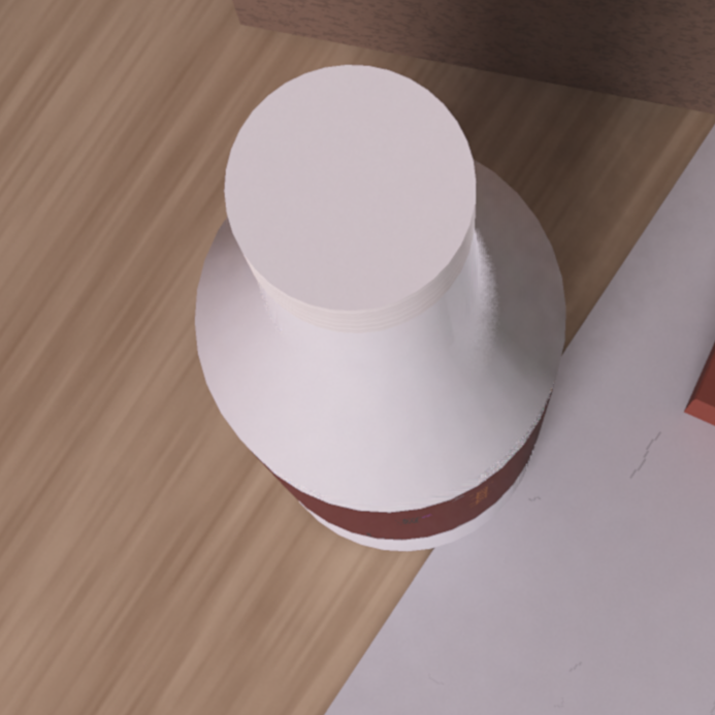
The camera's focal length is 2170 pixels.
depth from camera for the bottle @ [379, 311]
0.258m

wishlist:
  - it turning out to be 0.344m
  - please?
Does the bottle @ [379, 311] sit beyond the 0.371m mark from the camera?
Nope

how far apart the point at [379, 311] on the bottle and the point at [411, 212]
0.012m

